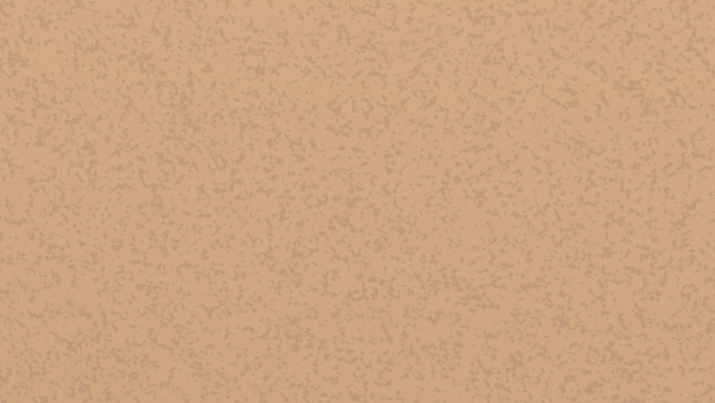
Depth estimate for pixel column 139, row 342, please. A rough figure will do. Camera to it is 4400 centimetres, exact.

That 4400 centimetres doesn't fit this picture. I'd estimate 43 centimetres.

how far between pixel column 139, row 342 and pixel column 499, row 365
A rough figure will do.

roughly 6 centimetres

